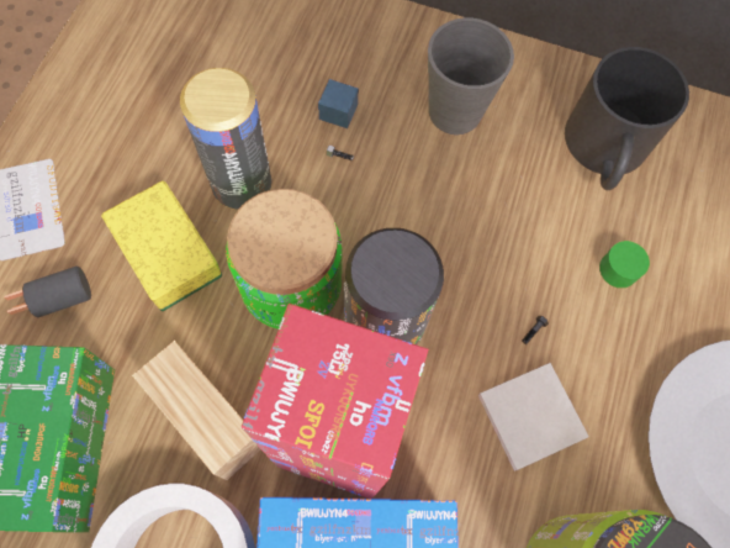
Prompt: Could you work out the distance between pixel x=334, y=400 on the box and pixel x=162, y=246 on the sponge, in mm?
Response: 275 mm

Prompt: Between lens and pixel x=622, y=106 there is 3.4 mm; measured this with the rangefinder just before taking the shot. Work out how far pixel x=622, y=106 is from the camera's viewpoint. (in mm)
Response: Roughly 651 mm. The 3.4 mm figure must have the wrong number or unit.

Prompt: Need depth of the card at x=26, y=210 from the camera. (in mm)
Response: 597 mm

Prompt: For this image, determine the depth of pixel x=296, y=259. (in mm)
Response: 485 mm

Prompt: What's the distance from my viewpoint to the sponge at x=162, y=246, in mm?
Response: 555 mm

